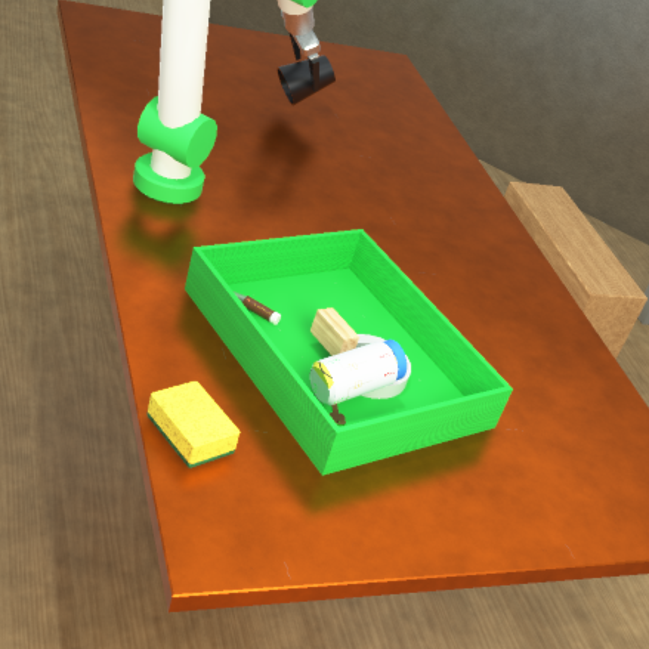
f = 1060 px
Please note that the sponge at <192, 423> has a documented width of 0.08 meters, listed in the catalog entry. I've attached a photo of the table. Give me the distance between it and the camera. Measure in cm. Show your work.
True span ≈ 8.0 cm (from the question)
Endpoints: (169, 441), (216, 403)
Span in pixels = √((216 − 169)² + (441 − 403)²) = 60 px
Depth = focal length × true span ÷ span in pixels = 1060 × 8.0 ÷ 60 = 141.3 cm
